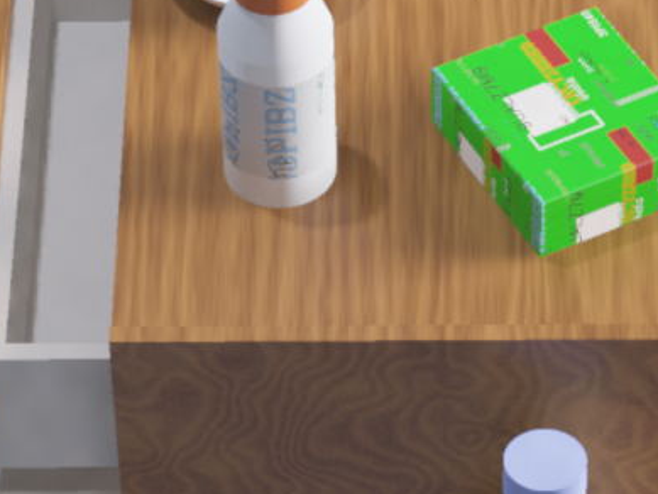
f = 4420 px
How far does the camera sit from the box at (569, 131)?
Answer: 1.65 metres.
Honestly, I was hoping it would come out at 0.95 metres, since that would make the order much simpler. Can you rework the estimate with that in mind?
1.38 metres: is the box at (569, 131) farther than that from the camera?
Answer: Yes.
